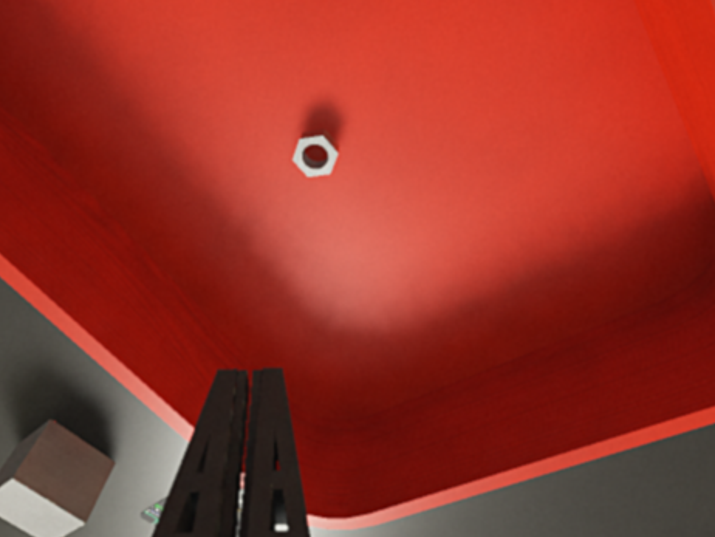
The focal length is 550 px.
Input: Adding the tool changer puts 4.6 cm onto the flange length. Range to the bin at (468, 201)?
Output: It's about 19 cm away.
